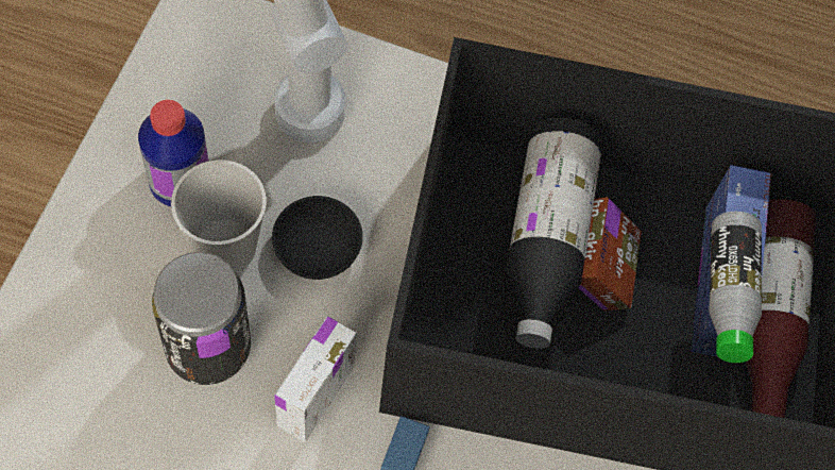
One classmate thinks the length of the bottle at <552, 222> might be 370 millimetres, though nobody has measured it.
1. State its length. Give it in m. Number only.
0.216
